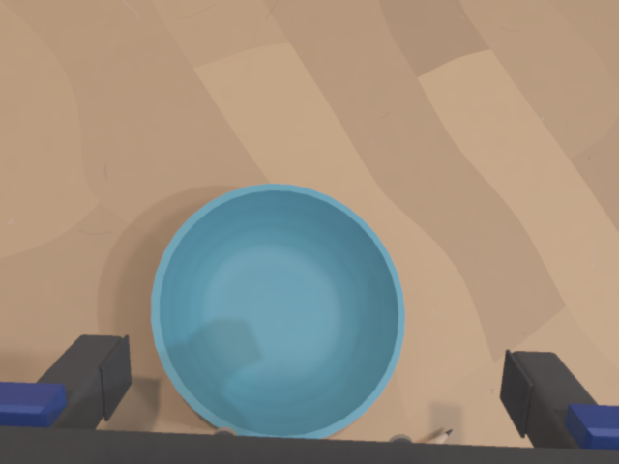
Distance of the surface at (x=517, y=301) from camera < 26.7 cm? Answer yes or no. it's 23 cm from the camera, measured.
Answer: Yes.
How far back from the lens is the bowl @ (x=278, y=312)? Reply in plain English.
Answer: Seen from the camera, the bowl @ (x=278, y=312) lies at a depth of 19.6 cm.
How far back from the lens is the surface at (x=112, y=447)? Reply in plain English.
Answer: The camera is separated from the surface at (x=112, y=447) by 8.2 cm.
